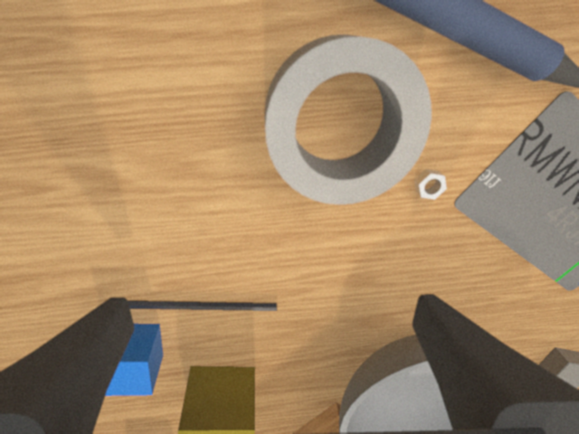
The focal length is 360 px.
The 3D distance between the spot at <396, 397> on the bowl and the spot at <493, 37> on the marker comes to 17.6 cm.
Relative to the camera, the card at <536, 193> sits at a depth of 14.3 cm.
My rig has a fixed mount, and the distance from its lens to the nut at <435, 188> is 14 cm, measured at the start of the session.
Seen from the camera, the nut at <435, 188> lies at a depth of 14 cm.
